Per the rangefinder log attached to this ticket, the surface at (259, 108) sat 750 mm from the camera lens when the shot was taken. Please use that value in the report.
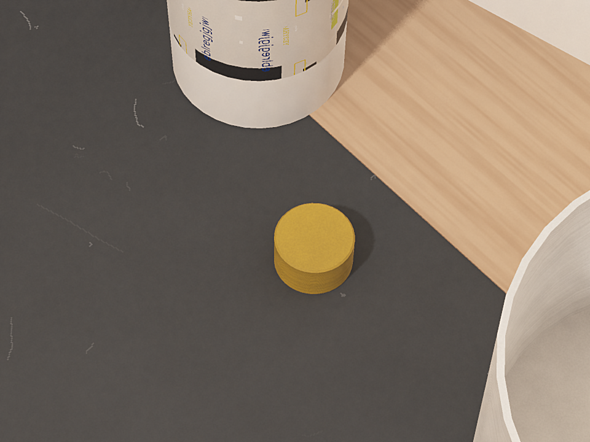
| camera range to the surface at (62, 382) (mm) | 694 |
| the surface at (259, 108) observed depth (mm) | 750 |
